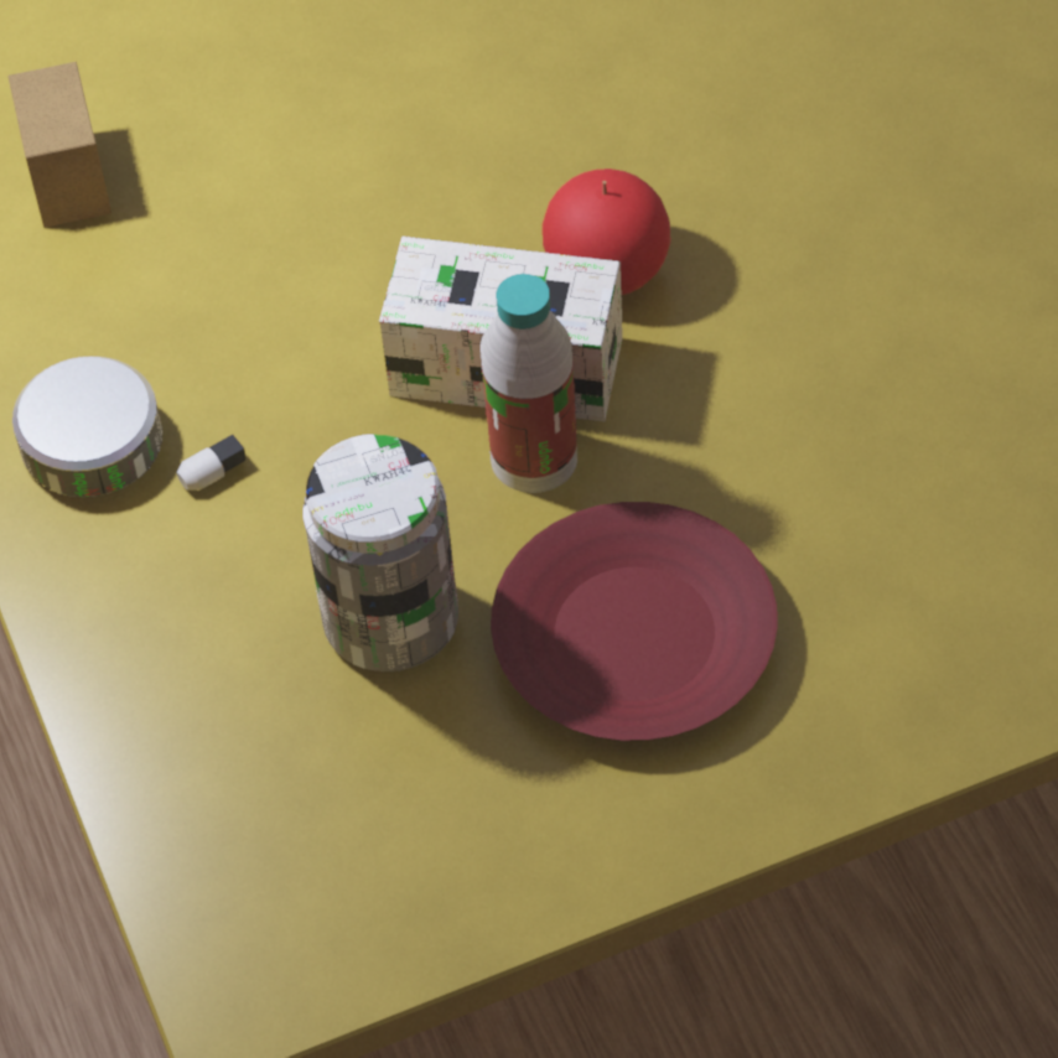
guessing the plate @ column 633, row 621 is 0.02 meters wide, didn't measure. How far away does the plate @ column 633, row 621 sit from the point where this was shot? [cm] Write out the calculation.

Actual span ≈ 16.3 cm
Opposite edges: (491, 620), (776, 620)
Span in pixels = 776 - 491 = 285 px
Focal length ≈ 3180 px
Depth = focal length · actual span / span in pixels = 3180 · 16.3 / 285 = 181.9 cm
